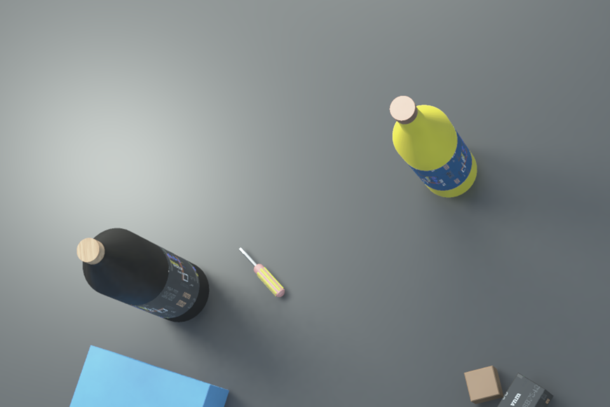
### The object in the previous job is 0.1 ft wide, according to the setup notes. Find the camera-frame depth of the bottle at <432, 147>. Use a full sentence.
The distance between the lens and the bottle at <432, 147> is 5.7 ft.

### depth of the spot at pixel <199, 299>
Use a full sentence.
Along the camera's viewing axis, the spot at pixel <199, 299> is 6.5 ft out.

